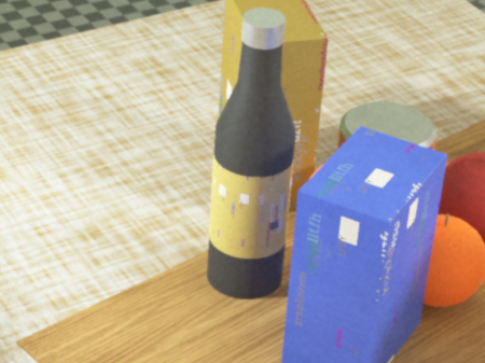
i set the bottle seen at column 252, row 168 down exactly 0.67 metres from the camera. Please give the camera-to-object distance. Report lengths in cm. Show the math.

Depth = 67.0 cm (your figure)
There's nothing to calculate: the depth is 67.0 cm.
